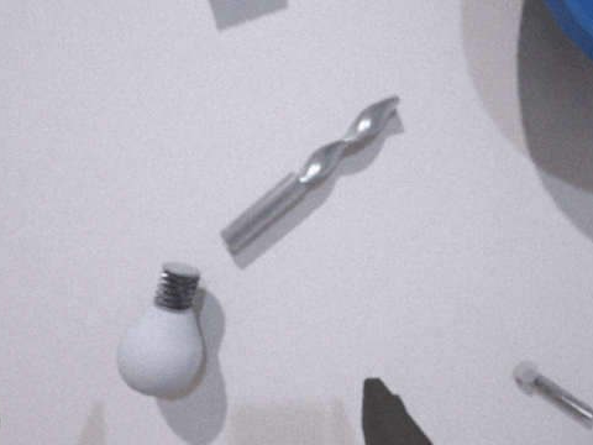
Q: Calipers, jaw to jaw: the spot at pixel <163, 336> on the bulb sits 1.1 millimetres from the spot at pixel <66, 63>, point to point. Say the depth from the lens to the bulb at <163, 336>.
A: Approx. 157 millimetres
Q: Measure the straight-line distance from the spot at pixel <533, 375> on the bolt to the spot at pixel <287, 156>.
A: Approx. 139 millimetres
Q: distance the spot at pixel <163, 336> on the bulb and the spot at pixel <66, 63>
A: Roughly 133 millimetres. The 1.1 millimetres figure must have the wrong number or unit.
